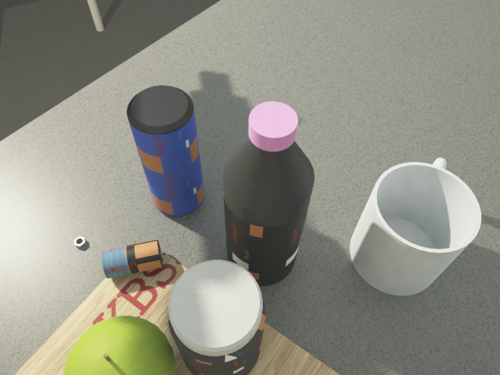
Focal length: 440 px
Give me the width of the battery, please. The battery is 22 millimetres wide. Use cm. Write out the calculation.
Actual span ~ 2.2 cm, as given
So the width is 2.2 cm.
